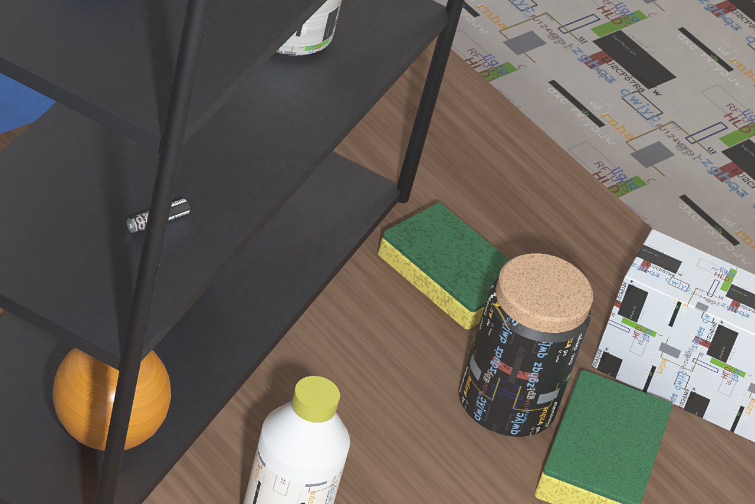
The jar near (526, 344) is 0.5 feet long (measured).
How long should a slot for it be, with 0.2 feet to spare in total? 0.7 feet
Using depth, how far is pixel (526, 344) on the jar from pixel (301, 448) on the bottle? 0.8 feet
